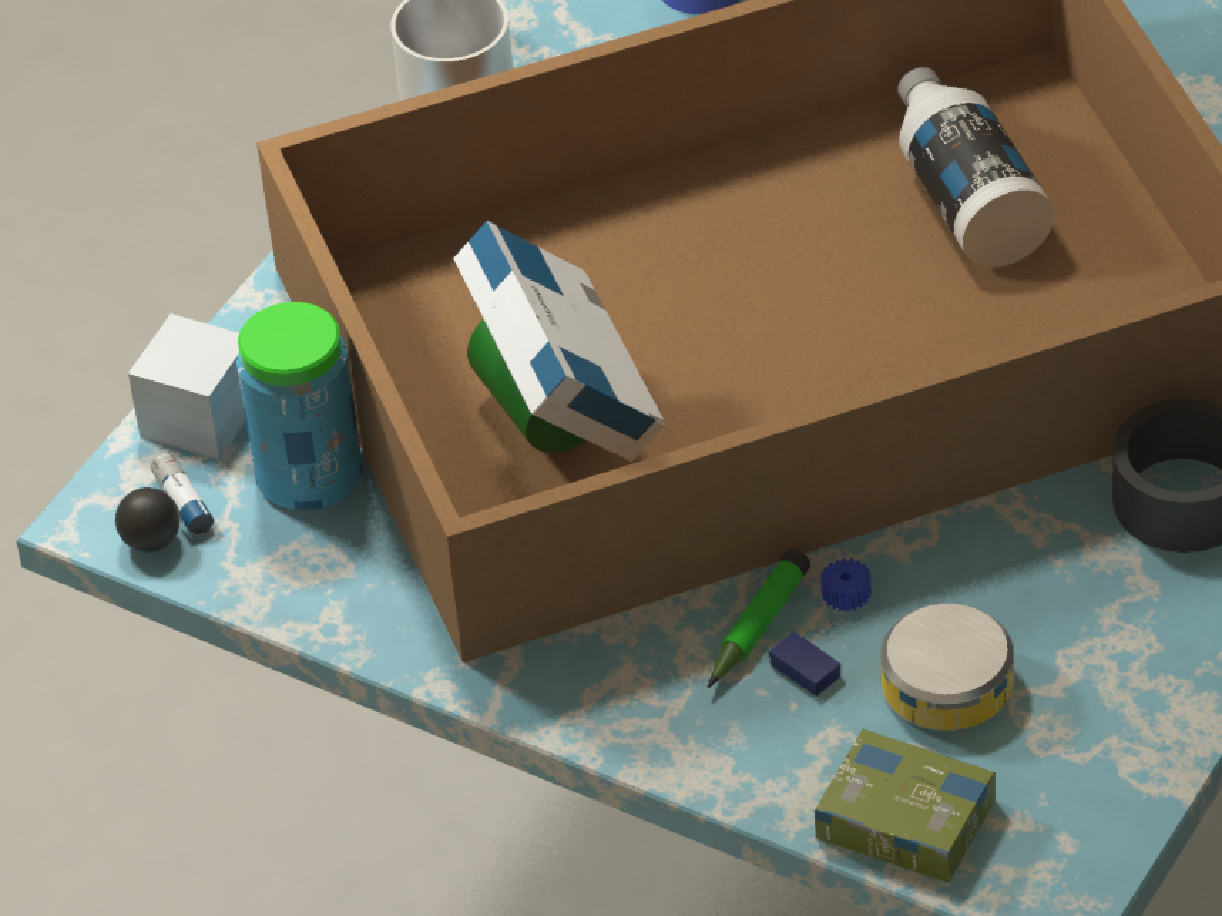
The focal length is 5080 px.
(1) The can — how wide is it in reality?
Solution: About 0.08 m across.
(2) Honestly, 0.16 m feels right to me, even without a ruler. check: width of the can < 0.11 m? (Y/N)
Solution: Y.
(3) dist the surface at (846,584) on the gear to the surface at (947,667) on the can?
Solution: Approximately 0.11 m.
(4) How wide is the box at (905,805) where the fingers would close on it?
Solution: About 0.1 m across.
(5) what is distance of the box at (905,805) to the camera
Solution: It's 3.16 m away.
